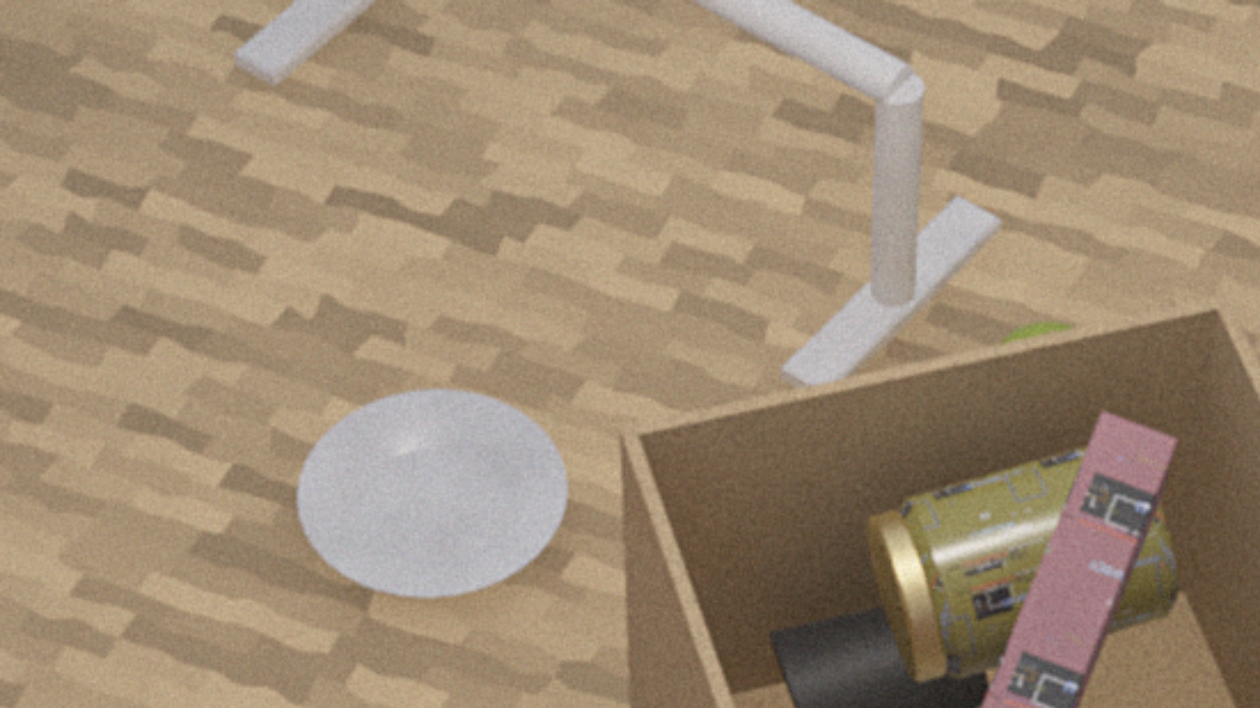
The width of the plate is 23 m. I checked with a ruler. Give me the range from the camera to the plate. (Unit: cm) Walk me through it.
23 m can't be right, so I'll go by the picture.
Real size ≈ 13.8 cm
Opposite edges: (298, 493), (564, 493)
Size in the image = 564 - 298 = 266 px
Focal length ≈ 4450 px
Distance = focal length · real size / size in the image = 4450 · 13.8 / 266 = 230.9 cm
